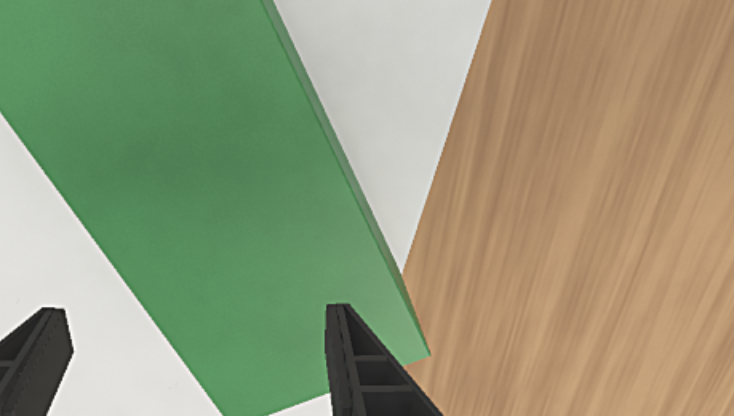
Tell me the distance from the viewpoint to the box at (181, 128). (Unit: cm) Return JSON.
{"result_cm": 19}
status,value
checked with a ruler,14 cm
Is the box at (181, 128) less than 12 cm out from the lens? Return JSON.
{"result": false}
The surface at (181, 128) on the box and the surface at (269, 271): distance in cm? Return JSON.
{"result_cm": 5}
